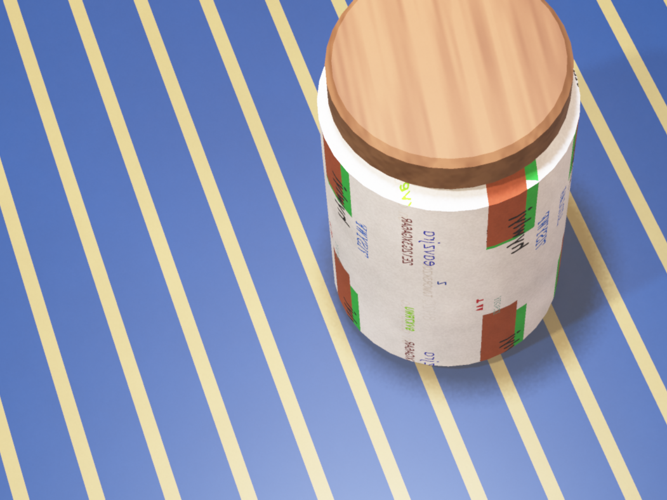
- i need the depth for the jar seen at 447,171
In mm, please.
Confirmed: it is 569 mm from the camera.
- 569 mm
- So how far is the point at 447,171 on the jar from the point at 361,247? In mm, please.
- 71 mm
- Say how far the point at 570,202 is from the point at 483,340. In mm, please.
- 85 mm
